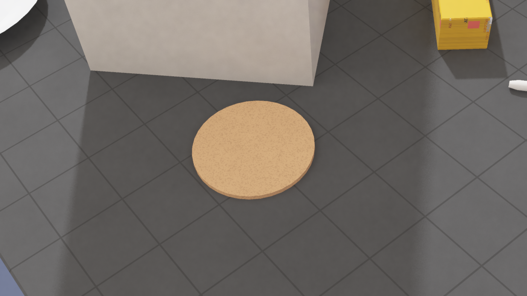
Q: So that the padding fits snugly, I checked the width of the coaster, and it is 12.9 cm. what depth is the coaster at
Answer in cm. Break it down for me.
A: Actual size: about 12.9 cm (as stated)
Edges: (192, 155), (314, 144)
Apparent size = sqrt((314 - 192)^2 + (155 - 144)^2) = 122 px
Focal length: about 770 px
Depth = focal length * actual size / apparent size = 770 * 12.9 / 122 = 81.4 cm
